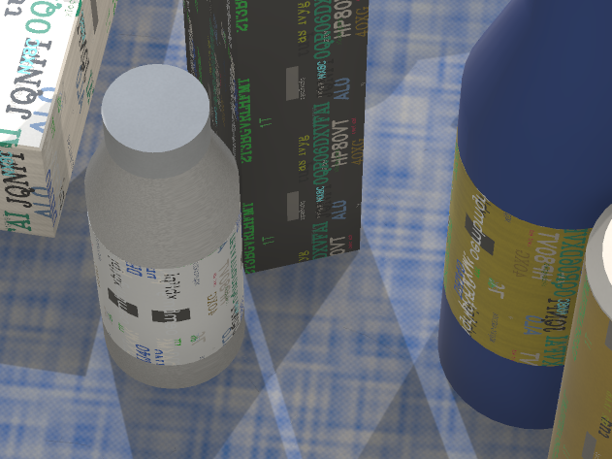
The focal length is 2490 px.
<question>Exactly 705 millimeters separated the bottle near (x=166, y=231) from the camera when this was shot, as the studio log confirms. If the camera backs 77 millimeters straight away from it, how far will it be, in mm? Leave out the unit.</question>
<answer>782</answer>
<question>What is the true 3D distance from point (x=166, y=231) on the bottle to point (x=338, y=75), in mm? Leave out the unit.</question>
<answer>69</answer>
